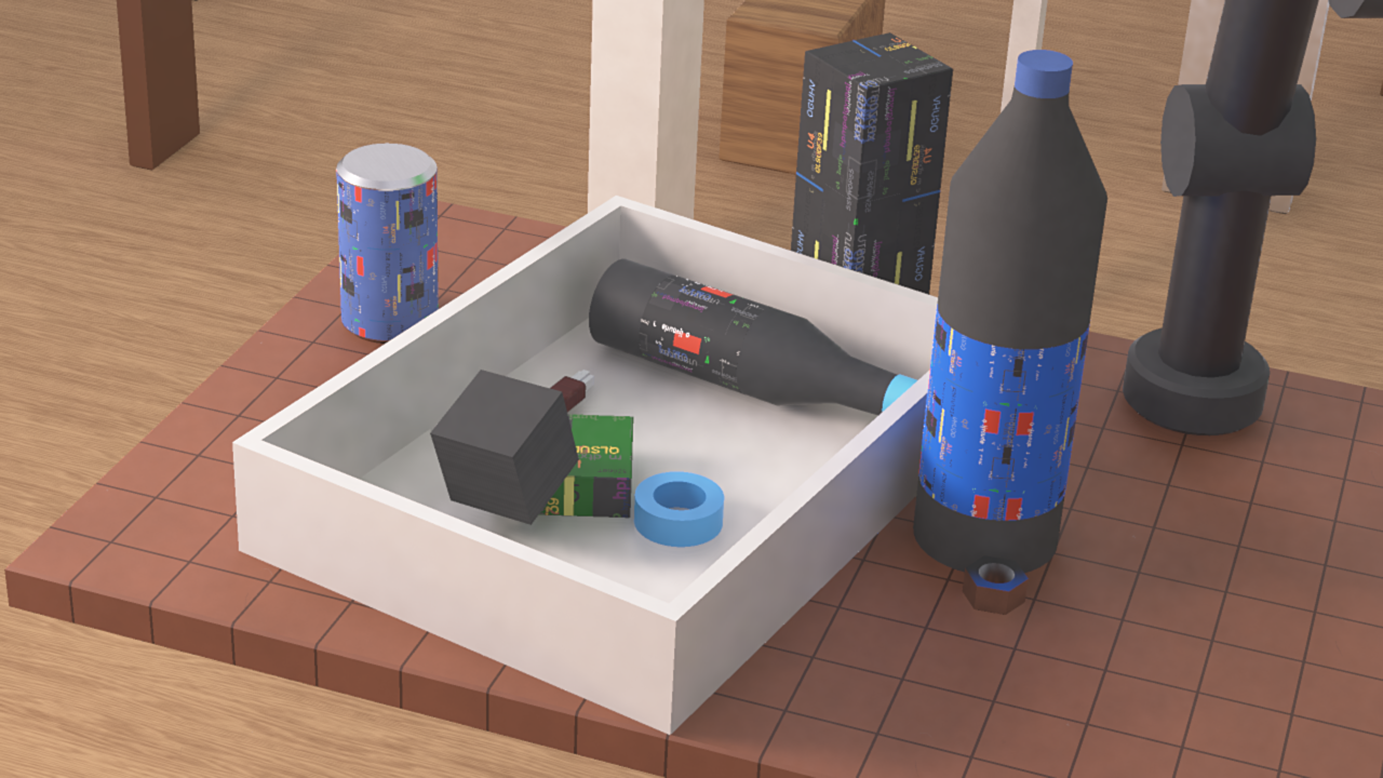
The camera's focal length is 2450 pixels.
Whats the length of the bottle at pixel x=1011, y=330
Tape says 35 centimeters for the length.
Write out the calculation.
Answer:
Real span = 35.0 cm (from the question)
No estimate is needed, so the answer is 35.0 cm.
